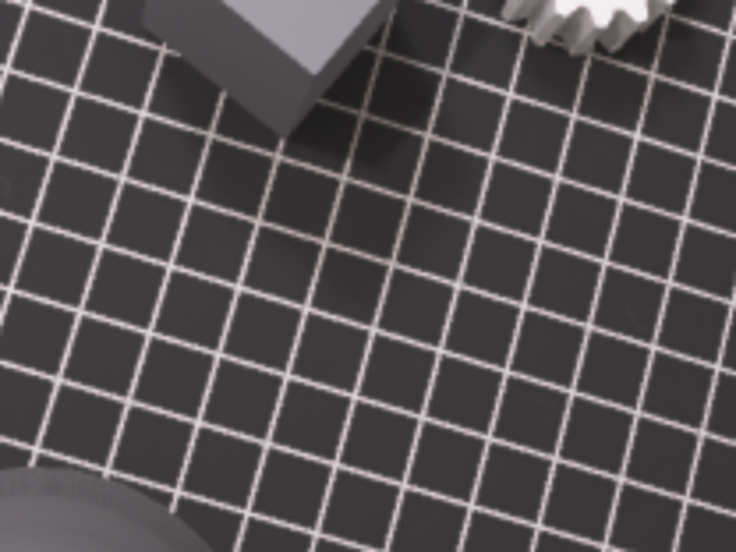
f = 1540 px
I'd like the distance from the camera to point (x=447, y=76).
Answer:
Approx. 289 mm.
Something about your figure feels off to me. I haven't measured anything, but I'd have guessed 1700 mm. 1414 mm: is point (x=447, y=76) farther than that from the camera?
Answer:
No.
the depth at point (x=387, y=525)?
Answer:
Approx. 268 mm.
